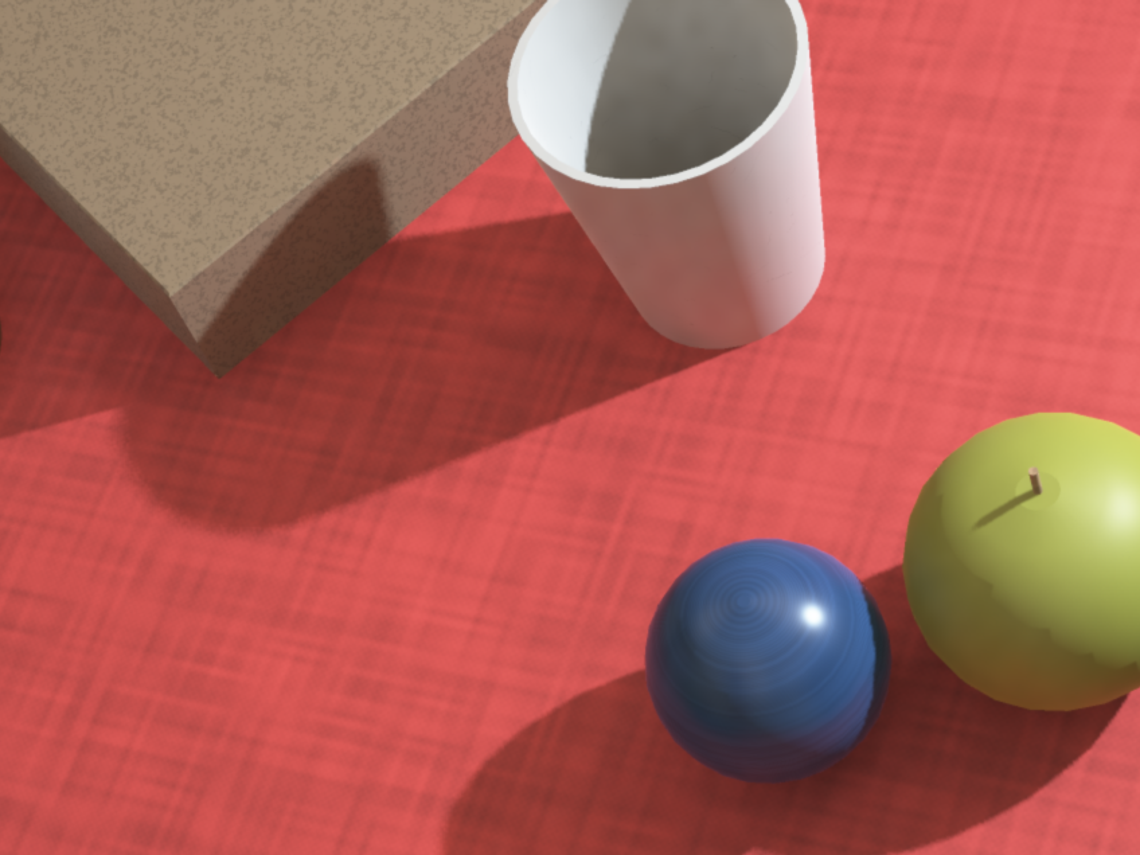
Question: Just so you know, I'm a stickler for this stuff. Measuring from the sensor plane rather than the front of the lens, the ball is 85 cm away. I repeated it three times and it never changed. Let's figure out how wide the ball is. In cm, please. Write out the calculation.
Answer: Distance from the camera ≈ 85.0 cm (as stated)
Endpoints: (681, 574), (854, 747)
Size in the image = √((854 − 681)² + (747 − 574)²) = 245 px
Focal length ≈ 3240 px
Physical size = distance from the camera × size in the image ÷ focal length = 85.0 × 245 ÷ 3240 = 6.4 cm
